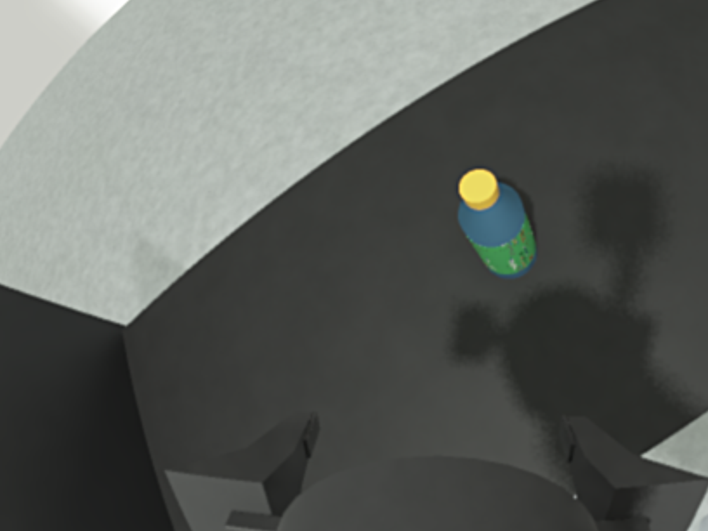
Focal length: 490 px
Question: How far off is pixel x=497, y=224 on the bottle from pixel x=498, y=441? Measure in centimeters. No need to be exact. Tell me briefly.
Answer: It comes to 22 cm.

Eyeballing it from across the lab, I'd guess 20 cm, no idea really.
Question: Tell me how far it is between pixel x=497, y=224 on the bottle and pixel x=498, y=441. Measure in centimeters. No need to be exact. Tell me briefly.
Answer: About 22 cm, straight-line.

